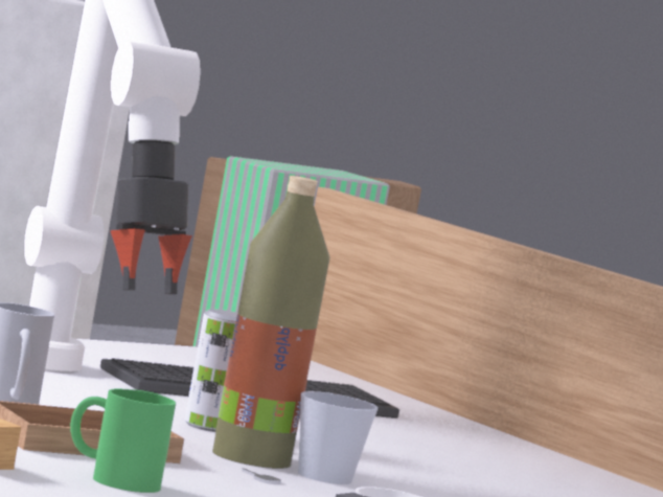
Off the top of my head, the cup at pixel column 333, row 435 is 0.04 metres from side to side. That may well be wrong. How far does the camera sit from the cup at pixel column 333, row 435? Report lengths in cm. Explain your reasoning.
Real span ≈ 7.0 cm
Endpoints: (300, 433), (364, 444)
Apparent span = √((364 − 300)² + (444 − 433)²) = 65 px
Focal length ≈ 2710 px
Distance = focal length × real span ÷ apparent span = 2710 × 7.0 ÷ 65 = 291.8 cm
